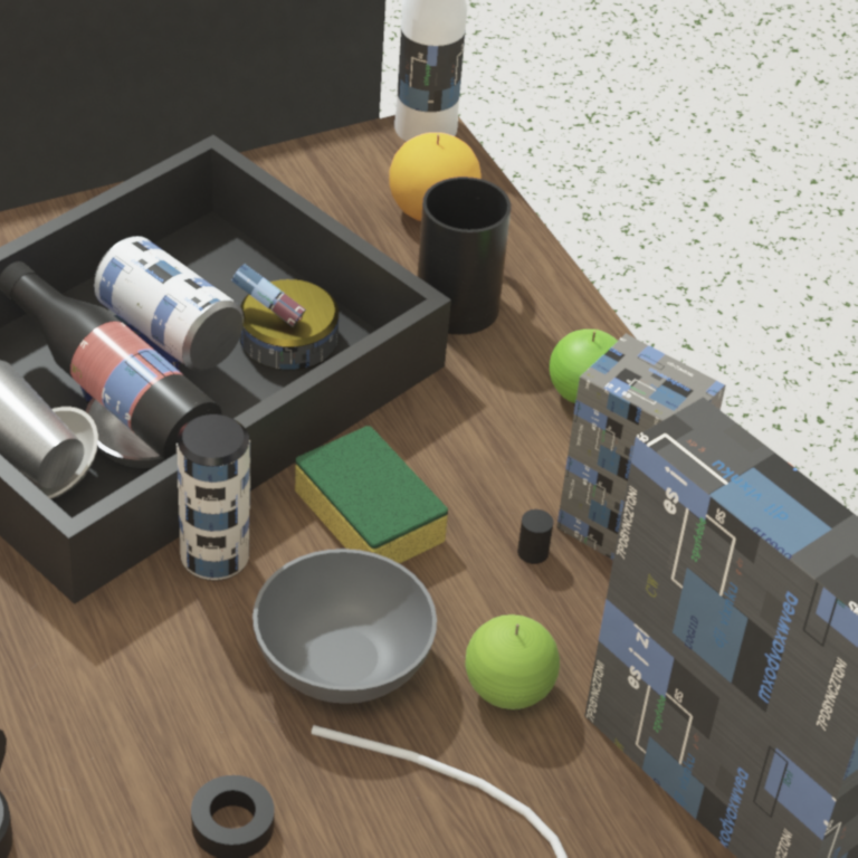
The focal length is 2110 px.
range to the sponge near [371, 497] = 1.6 metres
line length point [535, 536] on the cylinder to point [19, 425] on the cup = 0.4 metres
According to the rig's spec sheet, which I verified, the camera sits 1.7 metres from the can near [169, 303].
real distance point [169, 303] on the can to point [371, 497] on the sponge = 0.2 metres
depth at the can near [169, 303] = 1.7 metres
